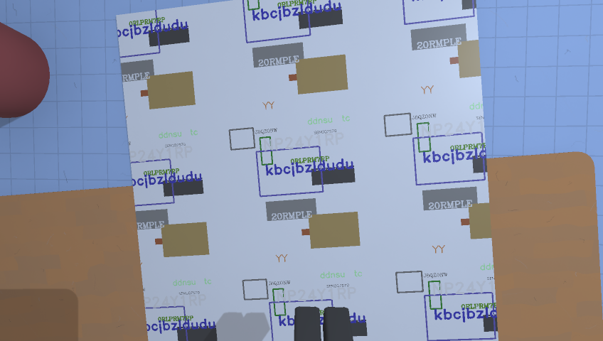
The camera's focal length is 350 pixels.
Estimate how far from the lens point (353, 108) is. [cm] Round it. 20 centimeters.
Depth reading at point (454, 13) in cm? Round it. 19 centimeters.
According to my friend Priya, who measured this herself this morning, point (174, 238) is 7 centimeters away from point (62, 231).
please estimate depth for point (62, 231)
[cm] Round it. 21 centimeters.
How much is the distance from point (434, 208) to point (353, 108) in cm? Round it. 7 centimeters.
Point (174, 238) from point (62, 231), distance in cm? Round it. 7 centimeters.
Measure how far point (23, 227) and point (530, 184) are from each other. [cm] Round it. 29 centimeters.
